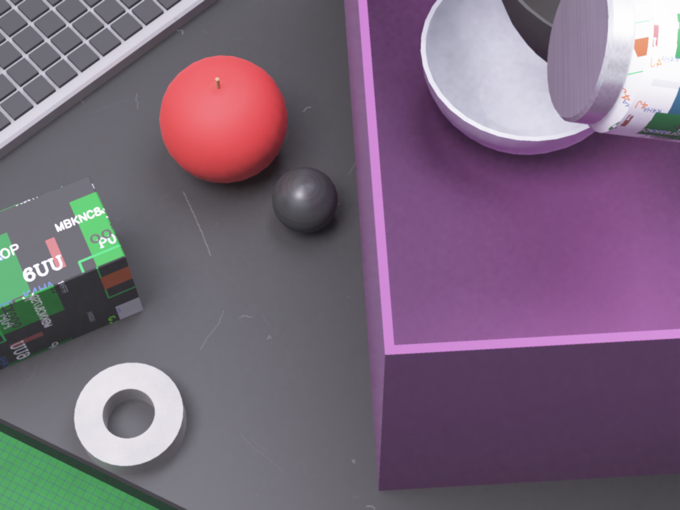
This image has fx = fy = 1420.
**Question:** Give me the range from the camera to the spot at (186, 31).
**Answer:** 100.7 centimeters

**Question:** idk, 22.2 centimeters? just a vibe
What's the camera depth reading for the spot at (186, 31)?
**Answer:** 100.7 centimeters

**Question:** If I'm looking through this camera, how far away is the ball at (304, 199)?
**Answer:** 90.1 centimeters

